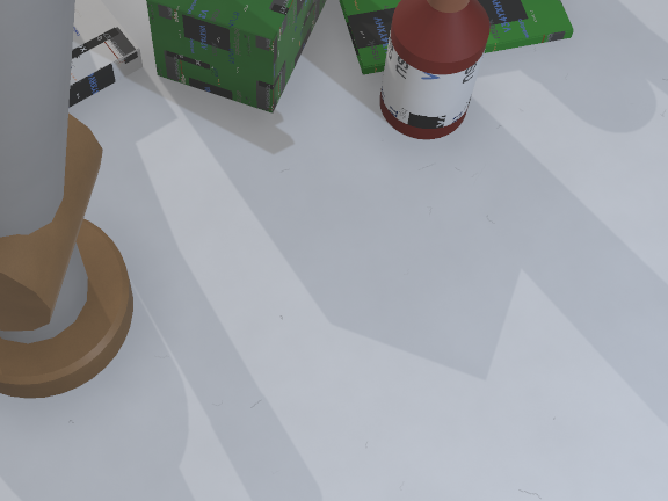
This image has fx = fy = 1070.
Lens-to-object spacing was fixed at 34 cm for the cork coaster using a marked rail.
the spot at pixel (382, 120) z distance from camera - 83 cm.
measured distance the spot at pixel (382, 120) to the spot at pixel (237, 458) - 29 cm.
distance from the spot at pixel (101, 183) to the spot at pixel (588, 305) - 36 cm.
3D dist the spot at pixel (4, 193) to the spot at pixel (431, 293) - 35 cm.
